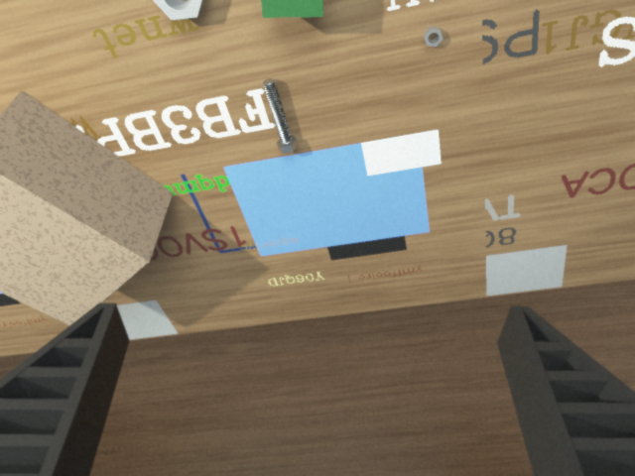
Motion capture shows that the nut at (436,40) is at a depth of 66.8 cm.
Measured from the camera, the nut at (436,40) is 66.8 cm away.
